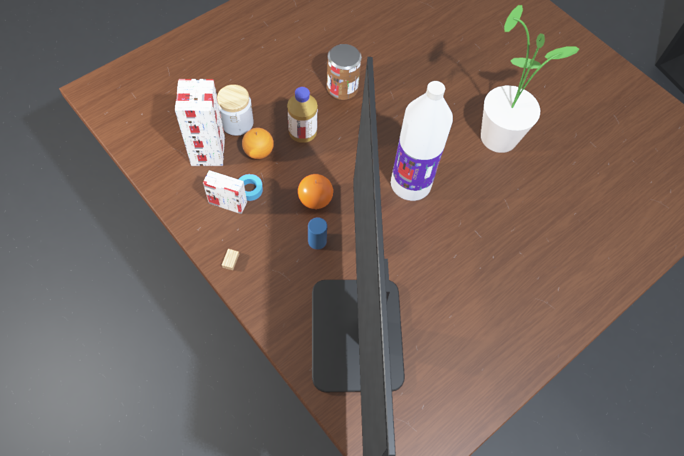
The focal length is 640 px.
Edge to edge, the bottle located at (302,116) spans 0.06 metres.
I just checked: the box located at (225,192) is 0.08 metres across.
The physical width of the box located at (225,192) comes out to 0.08 metres.
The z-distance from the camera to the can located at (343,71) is 1.28 metres.
